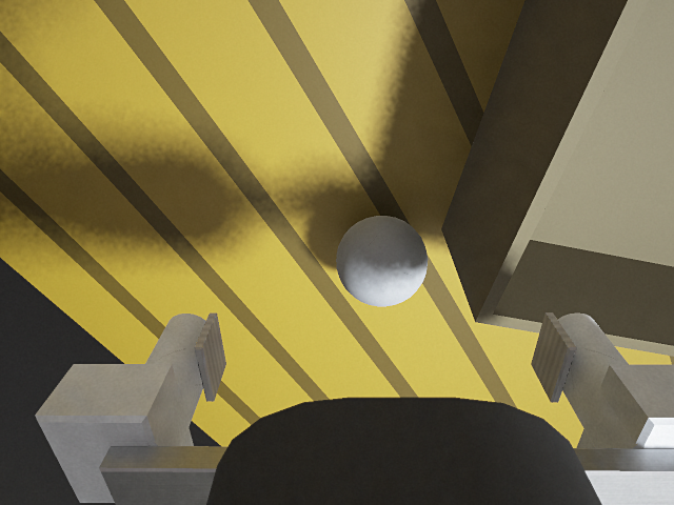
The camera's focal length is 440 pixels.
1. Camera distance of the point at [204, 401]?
Looks like 29 cm.
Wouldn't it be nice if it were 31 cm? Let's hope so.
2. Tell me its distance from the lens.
Maybe 29 cm.
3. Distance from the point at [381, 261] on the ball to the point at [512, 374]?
My estimate is 15 cm.
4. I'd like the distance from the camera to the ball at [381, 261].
18 cm.
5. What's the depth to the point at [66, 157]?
Around 21 cm.
